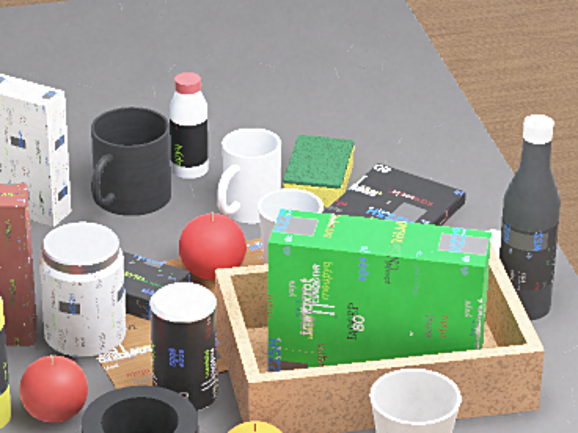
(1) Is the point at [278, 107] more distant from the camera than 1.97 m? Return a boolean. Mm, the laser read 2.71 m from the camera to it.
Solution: true
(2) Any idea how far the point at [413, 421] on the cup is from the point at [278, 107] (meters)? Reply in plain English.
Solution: It comes to 0.68 m.
